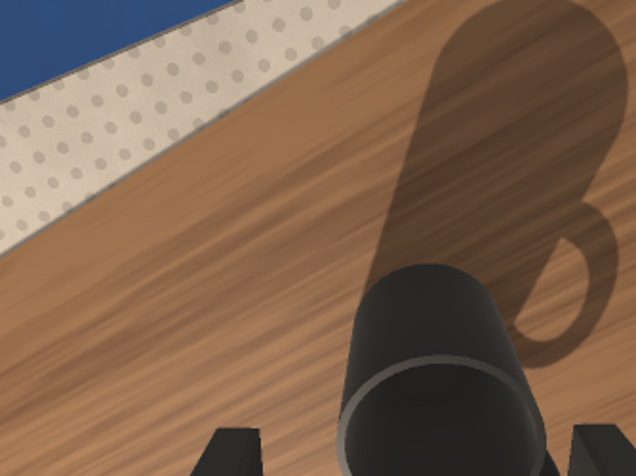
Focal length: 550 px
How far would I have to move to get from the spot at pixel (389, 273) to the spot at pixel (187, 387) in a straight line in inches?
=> 4.7 inches
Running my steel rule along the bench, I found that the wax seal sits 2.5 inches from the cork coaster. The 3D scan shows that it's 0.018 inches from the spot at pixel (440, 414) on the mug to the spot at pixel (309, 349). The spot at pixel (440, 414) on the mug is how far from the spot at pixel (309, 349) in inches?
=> It looks closer to 2.8 inches, so I'd double-check that 0.018 inches.
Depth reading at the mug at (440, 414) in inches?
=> 10 inches
